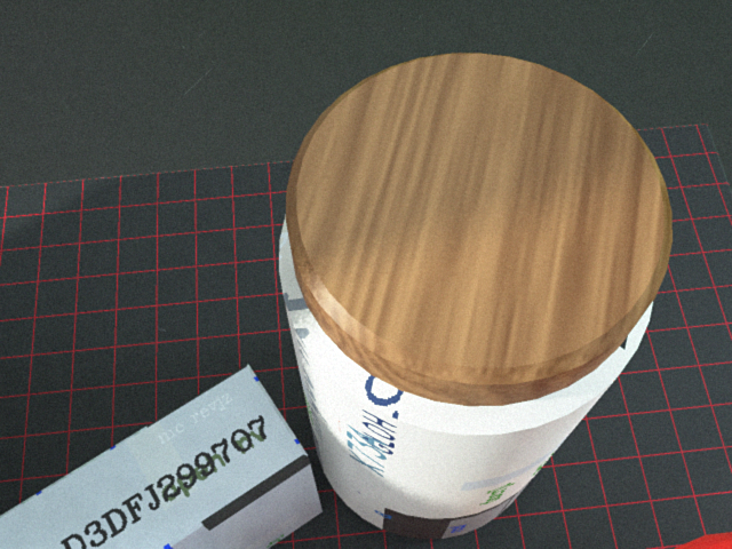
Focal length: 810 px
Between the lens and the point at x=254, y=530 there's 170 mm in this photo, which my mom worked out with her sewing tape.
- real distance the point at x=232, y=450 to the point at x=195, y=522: 14 mm.
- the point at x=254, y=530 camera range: 170 mm.
